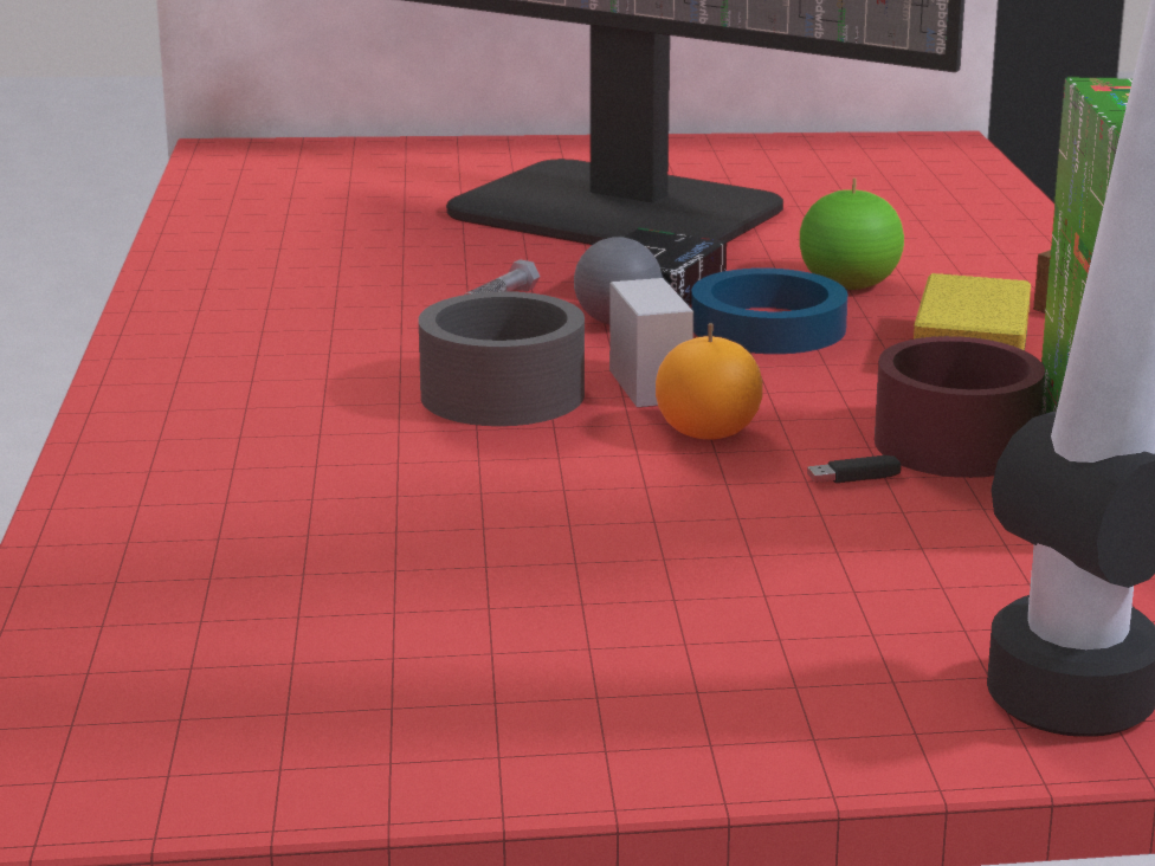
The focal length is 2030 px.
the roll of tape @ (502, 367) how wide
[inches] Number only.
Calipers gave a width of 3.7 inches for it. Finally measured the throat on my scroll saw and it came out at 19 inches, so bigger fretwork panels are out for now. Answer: 3.7
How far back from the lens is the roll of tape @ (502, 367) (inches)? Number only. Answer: 45
